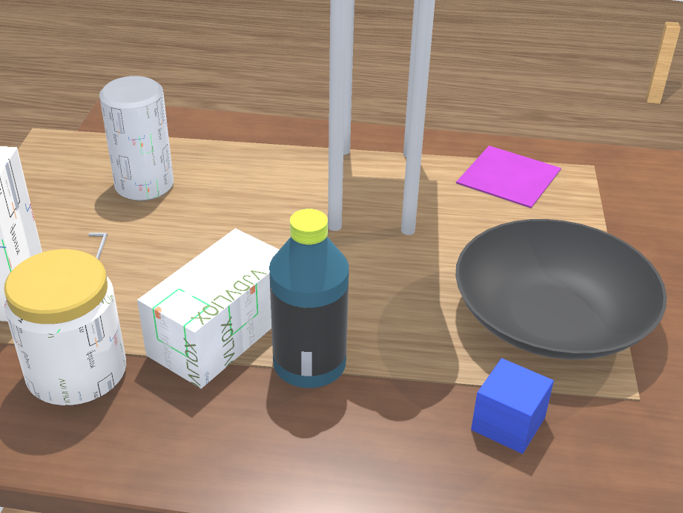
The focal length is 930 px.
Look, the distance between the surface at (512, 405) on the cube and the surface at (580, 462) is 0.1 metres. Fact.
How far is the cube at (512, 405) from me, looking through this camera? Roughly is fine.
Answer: 0.95 metres.
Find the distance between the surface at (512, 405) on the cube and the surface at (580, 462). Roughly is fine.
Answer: 0.1 metres.
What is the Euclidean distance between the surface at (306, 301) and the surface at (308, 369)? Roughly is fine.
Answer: 0.1 metres.
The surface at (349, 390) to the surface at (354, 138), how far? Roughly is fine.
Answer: 0.54 metres.
